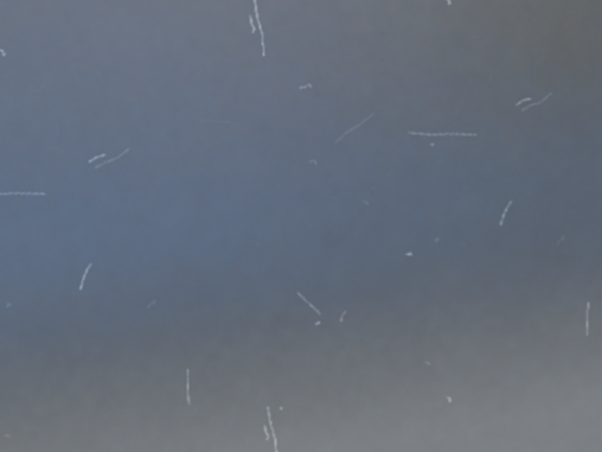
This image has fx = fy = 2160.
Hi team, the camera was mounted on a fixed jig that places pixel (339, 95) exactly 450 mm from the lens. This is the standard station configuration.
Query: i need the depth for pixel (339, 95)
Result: 450 mm
